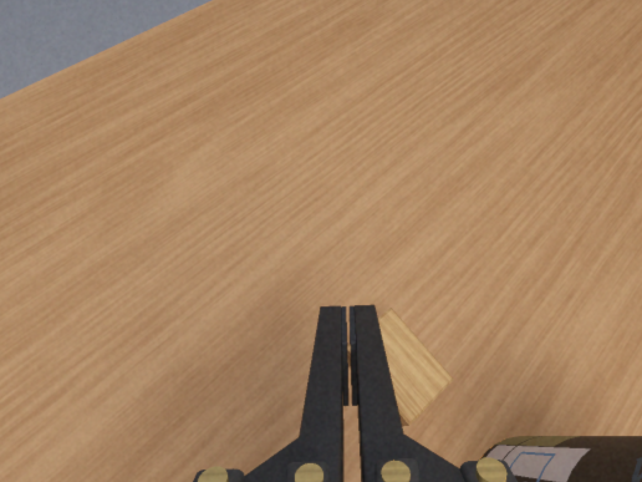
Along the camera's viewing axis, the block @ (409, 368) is 195 mm out.
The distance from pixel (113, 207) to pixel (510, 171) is 240 mm.
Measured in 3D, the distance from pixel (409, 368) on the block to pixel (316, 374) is 111 mm.
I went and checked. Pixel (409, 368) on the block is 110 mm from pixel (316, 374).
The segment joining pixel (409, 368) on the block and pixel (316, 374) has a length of 110 mm.
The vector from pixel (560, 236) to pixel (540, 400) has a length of 99 mm.
